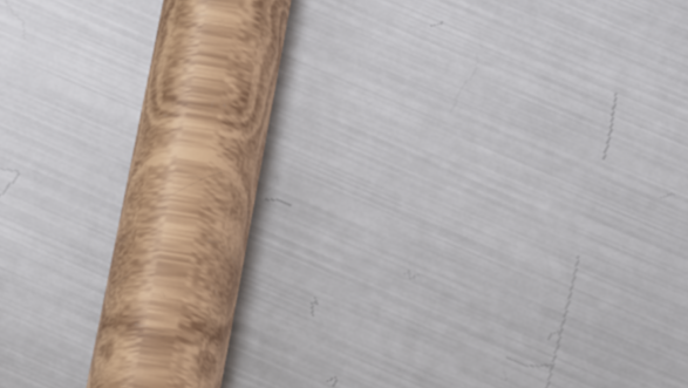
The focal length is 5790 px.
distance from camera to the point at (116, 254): 110.6 centimeters
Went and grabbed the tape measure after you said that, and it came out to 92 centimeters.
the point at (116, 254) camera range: 92 centimeters
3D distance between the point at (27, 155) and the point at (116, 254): 3.7 centimeters
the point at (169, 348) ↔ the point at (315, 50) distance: 8.2 centimeters
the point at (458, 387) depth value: 92.8 centimeters
